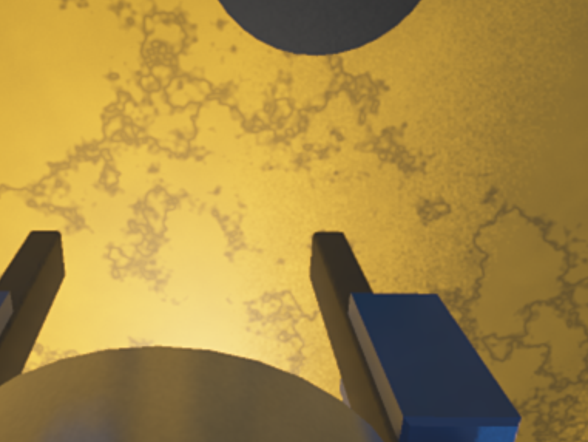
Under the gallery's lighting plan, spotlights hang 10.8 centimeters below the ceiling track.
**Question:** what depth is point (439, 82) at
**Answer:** Approximately 24.3 centimeters.

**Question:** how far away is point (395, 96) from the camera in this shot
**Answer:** 24.3 centimeters, roughly.

